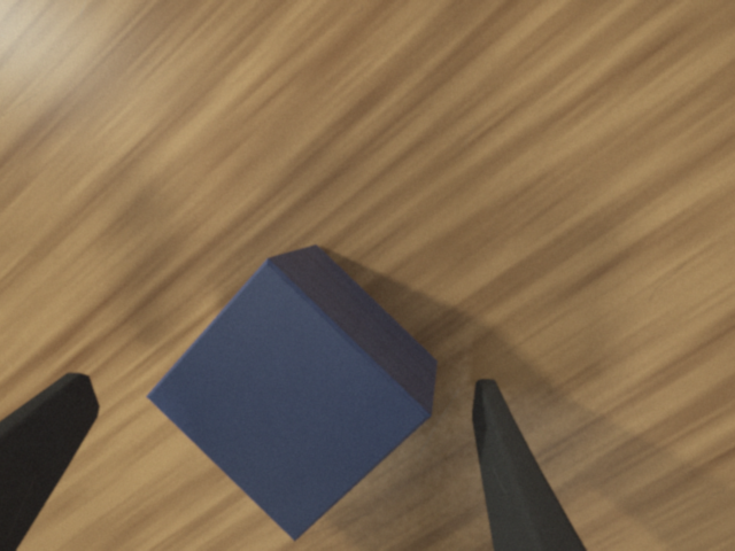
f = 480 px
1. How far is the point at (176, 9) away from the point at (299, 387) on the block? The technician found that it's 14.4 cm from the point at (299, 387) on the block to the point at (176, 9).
14.4 cm
